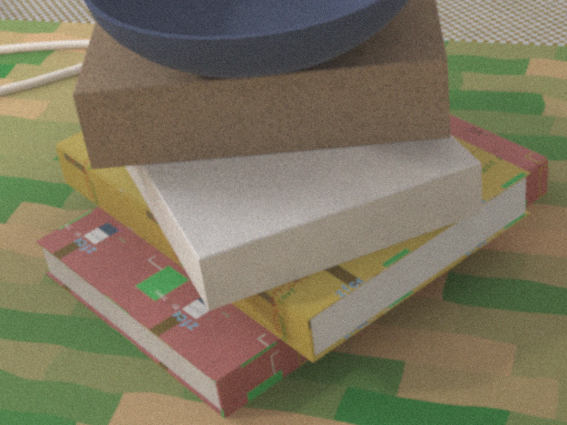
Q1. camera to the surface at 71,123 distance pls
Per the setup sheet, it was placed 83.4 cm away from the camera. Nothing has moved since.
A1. 83.4 cm

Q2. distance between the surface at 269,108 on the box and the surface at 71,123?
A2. 27.6 cm

